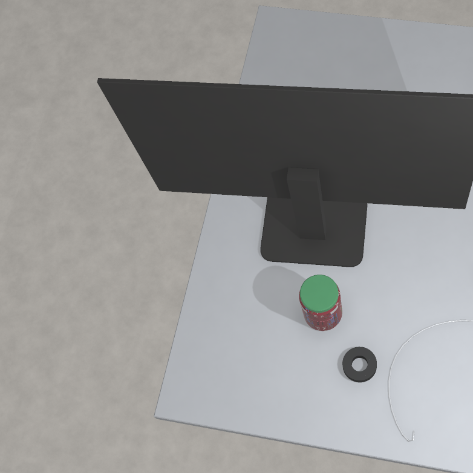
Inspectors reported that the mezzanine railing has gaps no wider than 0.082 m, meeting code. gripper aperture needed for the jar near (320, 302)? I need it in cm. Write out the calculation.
Depth ≈ 143.8 cm
Edge pixels: (301, 306), (340, 299)
Span in the image = √((340 - 301)² + (306 - 299)²) = 40 px
Focal length ≈ 760 px
Real span = depth · span in the image / focal length = 143.8 · 40 / 760 = 7.6 cm
